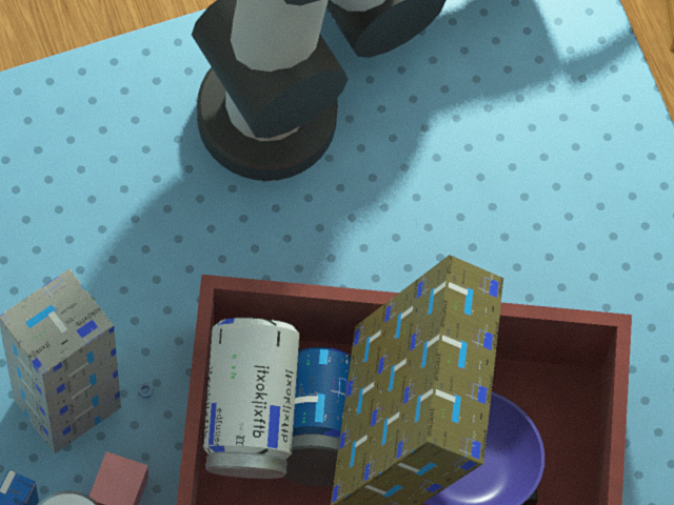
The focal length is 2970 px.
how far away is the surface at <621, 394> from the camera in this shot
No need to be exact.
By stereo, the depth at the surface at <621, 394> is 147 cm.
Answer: It's 147 cm, as stated.
